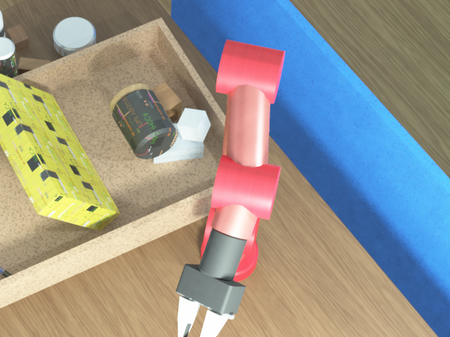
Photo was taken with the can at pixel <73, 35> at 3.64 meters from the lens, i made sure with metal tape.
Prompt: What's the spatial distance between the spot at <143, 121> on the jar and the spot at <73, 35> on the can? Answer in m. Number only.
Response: 0.43

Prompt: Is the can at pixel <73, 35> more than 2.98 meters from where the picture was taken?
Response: yep

